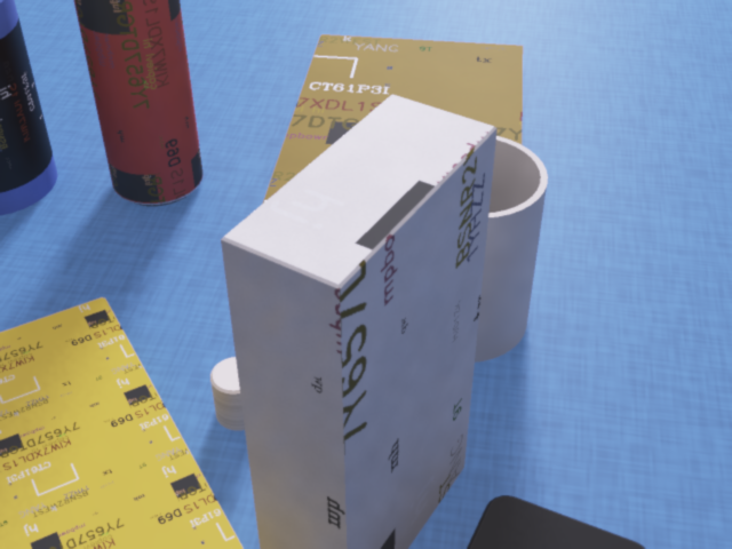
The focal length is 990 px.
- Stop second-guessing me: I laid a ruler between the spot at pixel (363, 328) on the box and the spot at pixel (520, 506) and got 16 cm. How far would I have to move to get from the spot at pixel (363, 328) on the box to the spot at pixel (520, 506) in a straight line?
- 16 cm.
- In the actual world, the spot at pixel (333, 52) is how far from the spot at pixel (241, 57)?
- Approx. 6.8 cm.
